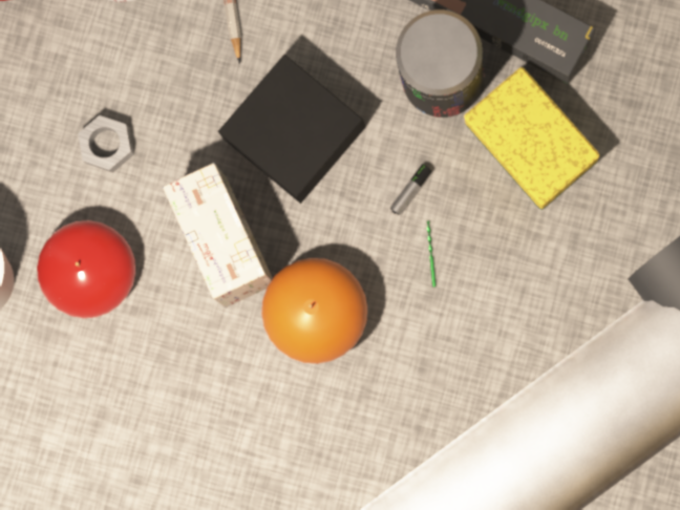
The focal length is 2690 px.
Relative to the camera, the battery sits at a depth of 2.13 m.
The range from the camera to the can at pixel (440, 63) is 2.03 m.
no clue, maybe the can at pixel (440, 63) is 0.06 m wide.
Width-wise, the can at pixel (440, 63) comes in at 0.07 m.
